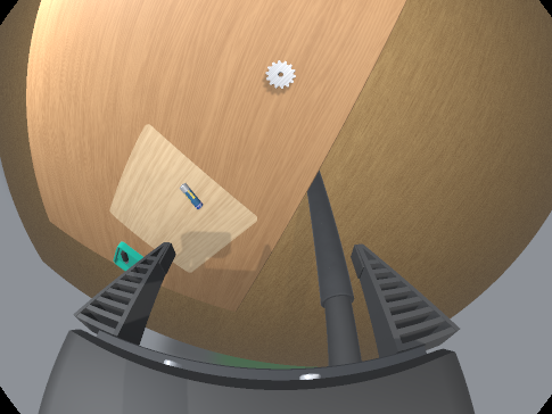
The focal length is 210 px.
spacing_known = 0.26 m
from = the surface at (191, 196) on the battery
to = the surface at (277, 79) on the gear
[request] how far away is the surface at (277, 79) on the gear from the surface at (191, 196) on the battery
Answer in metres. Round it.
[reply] 0.26
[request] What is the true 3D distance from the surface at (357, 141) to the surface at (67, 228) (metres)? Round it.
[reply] 1.59
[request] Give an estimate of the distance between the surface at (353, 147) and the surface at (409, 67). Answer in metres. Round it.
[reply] 0.68
